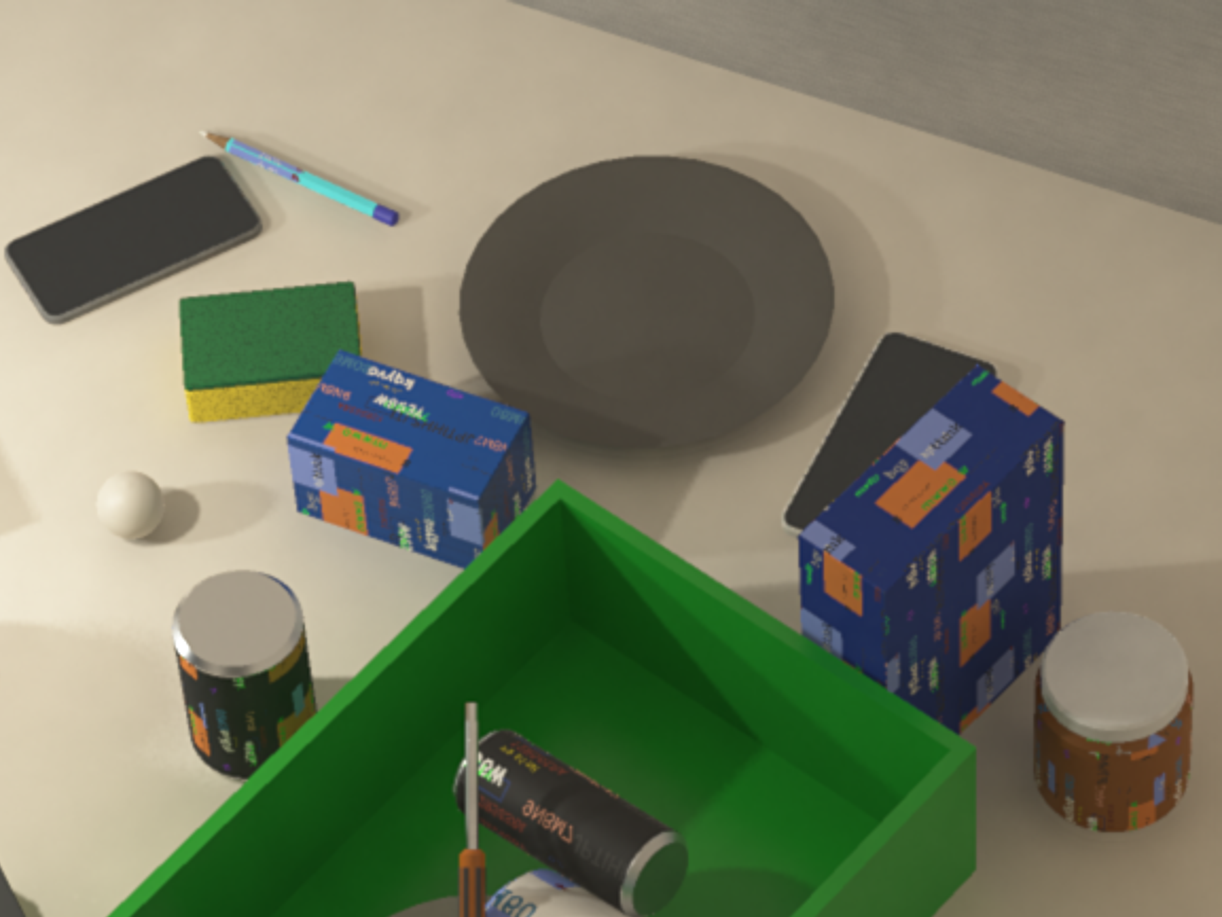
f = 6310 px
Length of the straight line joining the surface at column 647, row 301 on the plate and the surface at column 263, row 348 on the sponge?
Around 0.24 meters.

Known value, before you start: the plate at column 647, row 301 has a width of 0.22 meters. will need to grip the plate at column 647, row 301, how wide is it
0.22 meters wide.

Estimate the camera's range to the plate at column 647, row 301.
Depth: 3.74 meters.

